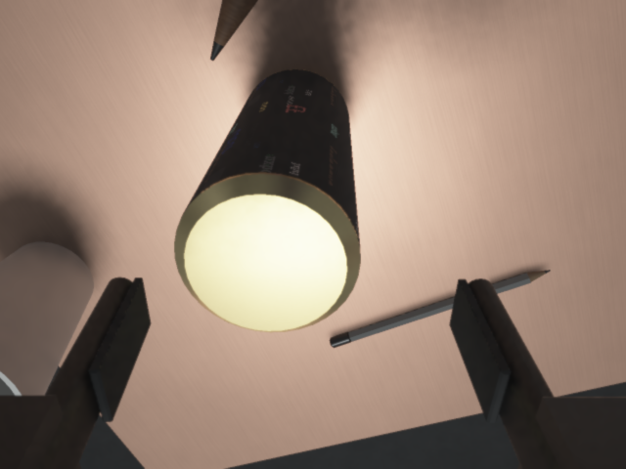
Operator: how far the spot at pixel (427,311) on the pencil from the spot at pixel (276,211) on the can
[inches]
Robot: 7.8
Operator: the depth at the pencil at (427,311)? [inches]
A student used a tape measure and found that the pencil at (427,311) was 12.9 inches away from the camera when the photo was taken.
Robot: 12.9
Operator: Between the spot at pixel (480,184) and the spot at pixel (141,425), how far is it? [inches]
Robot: 12.5
